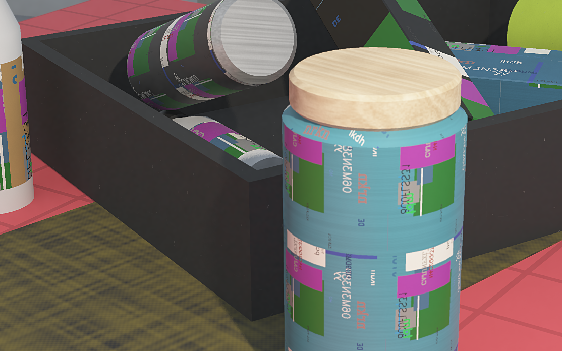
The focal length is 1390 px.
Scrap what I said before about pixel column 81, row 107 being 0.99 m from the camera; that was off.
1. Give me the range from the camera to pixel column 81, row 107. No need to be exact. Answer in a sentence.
Pixel column 81, row 107 is at a depth of 0.83 m.
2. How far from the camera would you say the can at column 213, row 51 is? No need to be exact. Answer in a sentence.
The camera sees the can at column 213, row 51 at a depth of 0.75 m.
